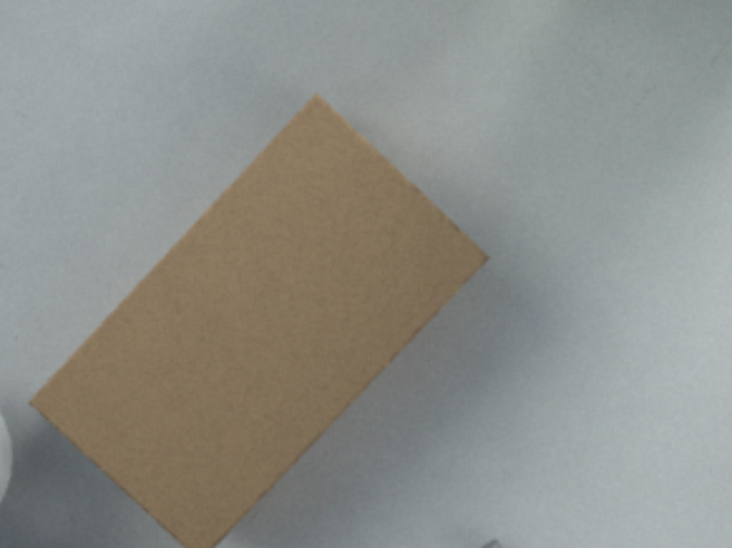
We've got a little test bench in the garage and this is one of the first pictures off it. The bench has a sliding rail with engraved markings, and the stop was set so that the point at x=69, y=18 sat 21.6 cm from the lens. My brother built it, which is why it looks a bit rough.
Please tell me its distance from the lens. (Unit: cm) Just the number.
21.6

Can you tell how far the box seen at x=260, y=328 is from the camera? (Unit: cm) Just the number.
19.4

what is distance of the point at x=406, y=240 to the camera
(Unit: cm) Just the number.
19.2

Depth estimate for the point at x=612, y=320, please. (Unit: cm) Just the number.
21.1

